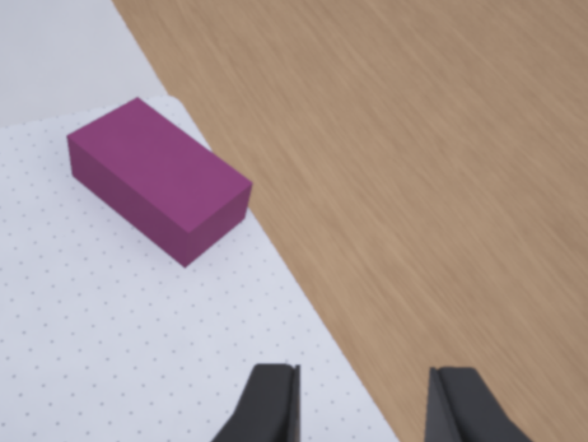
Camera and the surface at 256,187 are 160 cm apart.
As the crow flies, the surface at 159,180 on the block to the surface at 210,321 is 8 cm.
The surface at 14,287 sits 29 cm from the camera.
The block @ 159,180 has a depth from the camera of 31 cm.
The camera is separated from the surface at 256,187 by 160 cm.
